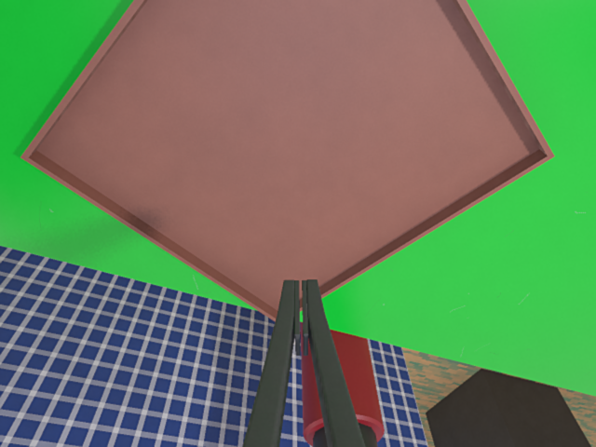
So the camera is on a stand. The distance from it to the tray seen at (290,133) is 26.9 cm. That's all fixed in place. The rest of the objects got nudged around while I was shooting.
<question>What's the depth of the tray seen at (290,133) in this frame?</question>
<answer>The tray seen at (290,133) is at a depth of 26.9 cm.</answer>
